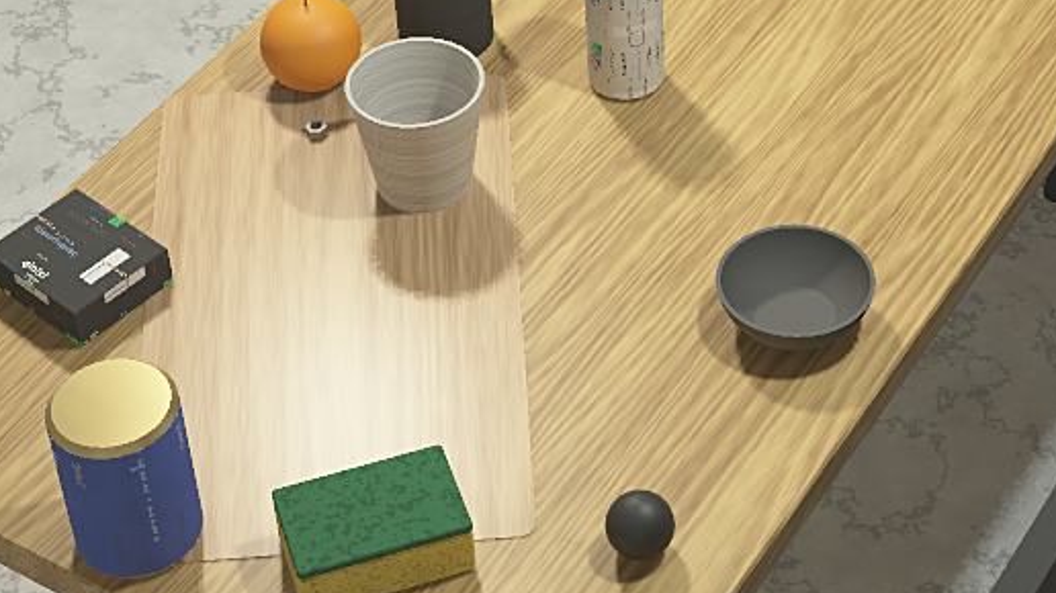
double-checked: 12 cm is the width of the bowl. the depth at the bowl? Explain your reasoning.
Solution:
Actual span ≈ 12.0 cm, as given
Endpoints: (717, 287), (874, 287)
Span in the image = 874 - 717 = 157 px
Focal length ≈ 2570 px
Depth = focal length * actual span / span in the image = 2570 * 12.0 / 157 = 196.4 cm
